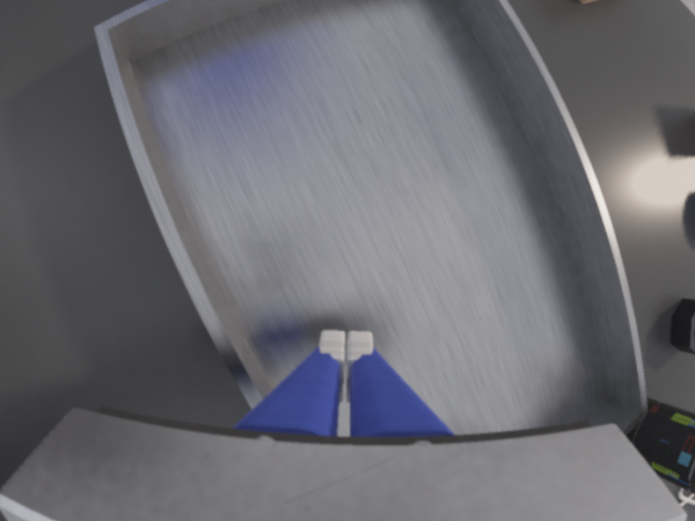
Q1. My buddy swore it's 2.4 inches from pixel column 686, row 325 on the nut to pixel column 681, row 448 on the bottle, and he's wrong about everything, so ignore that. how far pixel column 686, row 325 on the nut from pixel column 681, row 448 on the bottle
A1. 3.8 inches.

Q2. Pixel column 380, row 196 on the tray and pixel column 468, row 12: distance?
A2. 4.7 inches.

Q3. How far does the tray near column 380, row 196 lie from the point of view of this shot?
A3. 6.6 inches.

